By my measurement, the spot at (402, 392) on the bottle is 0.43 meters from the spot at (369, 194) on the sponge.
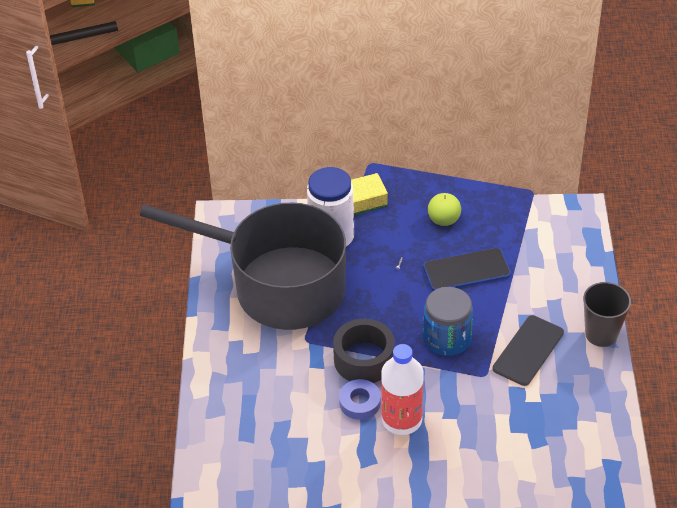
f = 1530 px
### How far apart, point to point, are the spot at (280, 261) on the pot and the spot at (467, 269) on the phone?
0.28 meters

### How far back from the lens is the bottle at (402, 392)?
2 meters

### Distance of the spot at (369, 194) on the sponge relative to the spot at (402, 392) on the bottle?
0.43 meters

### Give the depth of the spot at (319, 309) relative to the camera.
2.18 meters

